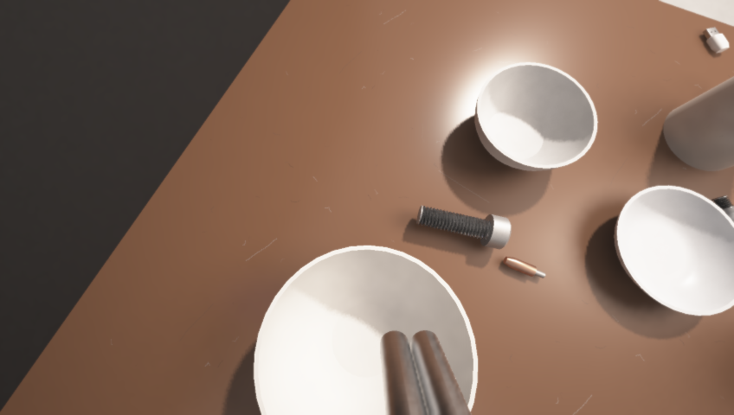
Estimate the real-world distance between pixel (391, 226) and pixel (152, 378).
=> About 25.5 centimeters.
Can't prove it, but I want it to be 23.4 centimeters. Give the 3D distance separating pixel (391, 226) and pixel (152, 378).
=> About 25.5 centimeters.
